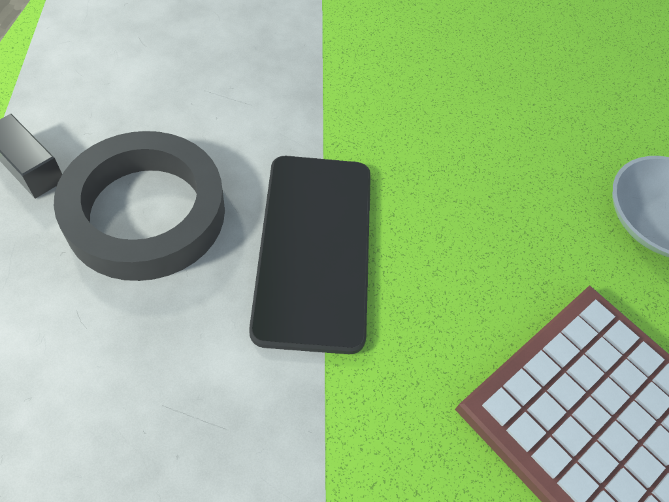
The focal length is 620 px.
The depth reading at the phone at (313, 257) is 16.5 inches.
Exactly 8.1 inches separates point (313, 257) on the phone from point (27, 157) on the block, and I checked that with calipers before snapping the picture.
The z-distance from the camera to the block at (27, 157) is 16.6 inches.
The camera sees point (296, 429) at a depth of 14.4 inches.
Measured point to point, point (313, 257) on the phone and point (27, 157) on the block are 8.1 inches apart.
